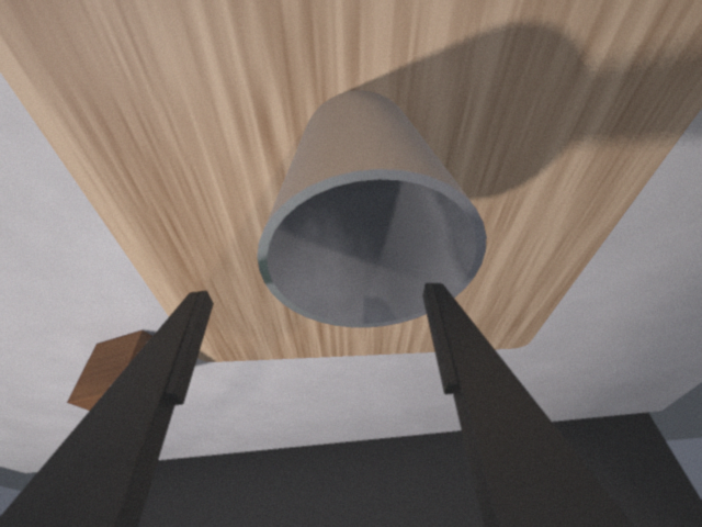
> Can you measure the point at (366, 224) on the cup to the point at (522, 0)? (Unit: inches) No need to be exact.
4 inches.
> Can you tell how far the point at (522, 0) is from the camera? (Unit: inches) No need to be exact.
5 inches.
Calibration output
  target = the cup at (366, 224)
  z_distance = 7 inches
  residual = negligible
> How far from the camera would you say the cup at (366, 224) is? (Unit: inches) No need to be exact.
7 inches.
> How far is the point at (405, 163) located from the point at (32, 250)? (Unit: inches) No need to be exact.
10 inches.
